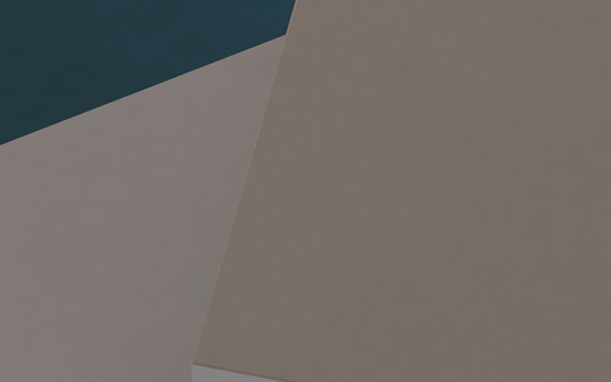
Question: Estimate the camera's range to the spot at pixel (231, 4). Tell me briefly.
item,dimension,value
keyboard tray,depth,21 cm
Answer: Roughly 267.6 cm from the viewpoint.

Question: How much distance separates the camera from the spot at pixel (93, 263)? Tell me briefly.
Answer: 73.8 cm.

